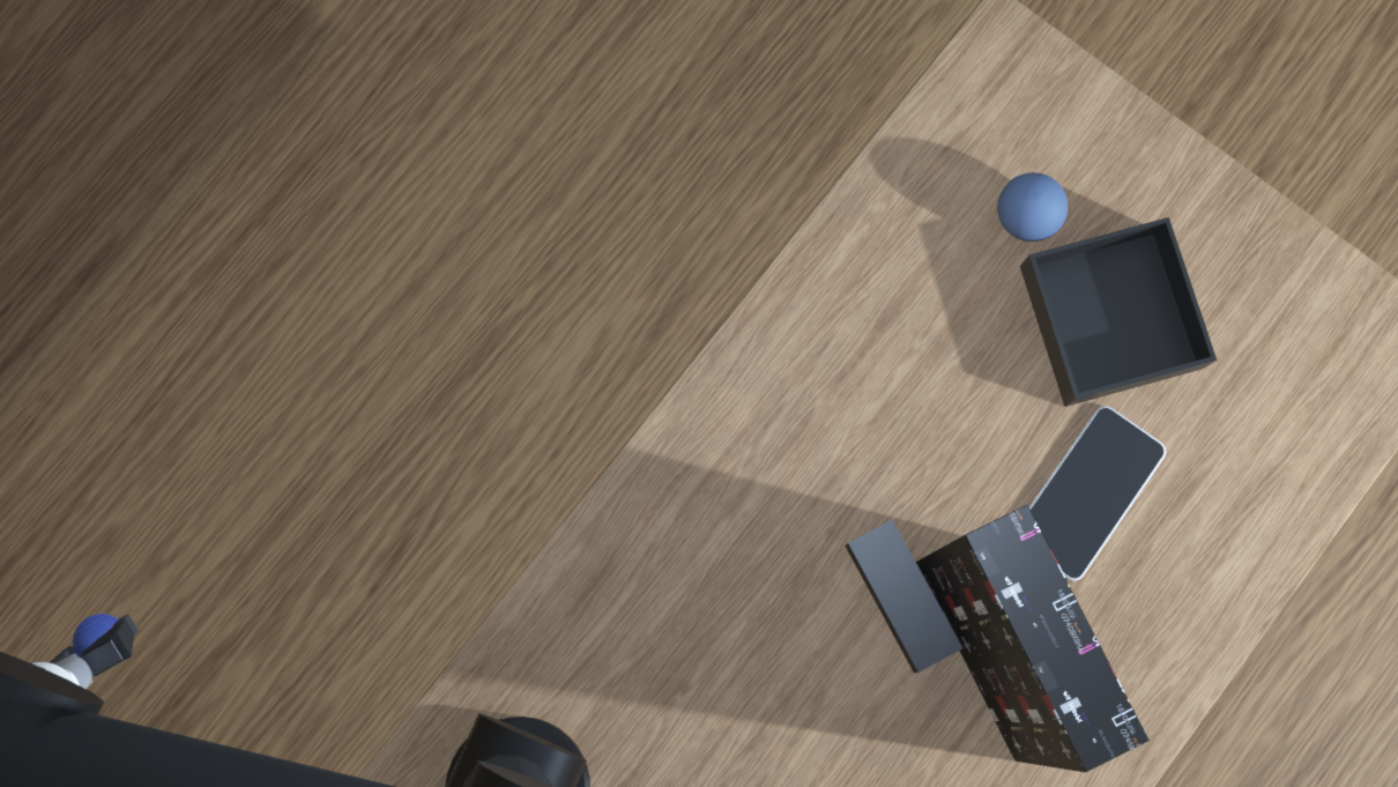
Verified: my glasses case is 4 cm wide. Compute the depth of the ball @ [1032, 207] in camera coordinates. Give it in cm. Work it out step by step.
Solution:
Real span ≈ 6.5 cm
Edge pixels: (997, 206), (1066, 206)
Span in pixels = 1066 − 997 = 69 px
Focal length ≈ 1810 px
Depth = focal length × real span / span in pixels = 1810 × 6.5 / 69 = 170.5 cm
